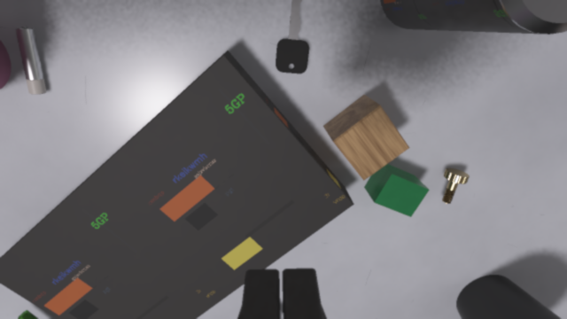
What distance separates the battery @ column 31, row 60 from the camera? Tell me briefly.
Around 231mm.

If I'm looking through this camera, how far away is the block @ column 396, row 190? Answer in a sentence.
The depth is 269mm.

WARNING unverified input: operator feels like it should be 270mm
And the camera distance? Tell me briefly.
About 269mm from the camera.

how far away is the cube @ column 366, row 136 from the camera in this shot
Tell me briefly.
Roughly 237mm.

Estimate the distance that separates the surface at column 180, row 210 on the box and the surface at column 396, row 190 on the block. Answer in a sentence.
I get 171mm.

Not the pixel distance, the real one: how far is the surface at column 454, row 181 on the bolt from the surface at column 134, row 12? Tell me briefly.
Around 280mm, point to point.

